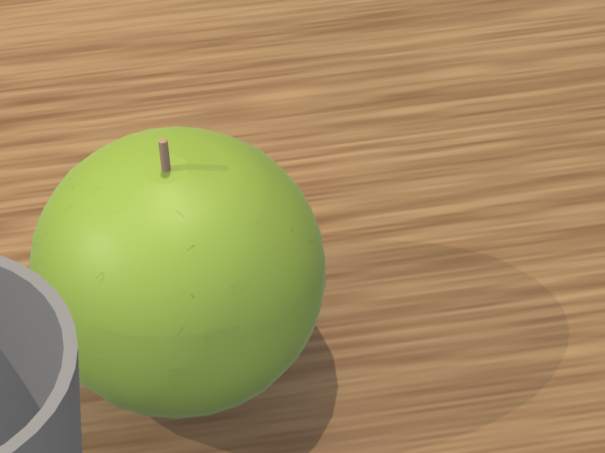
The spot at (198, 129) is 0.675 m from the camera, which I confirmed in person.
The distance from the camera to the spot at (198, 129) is 0.675 m.
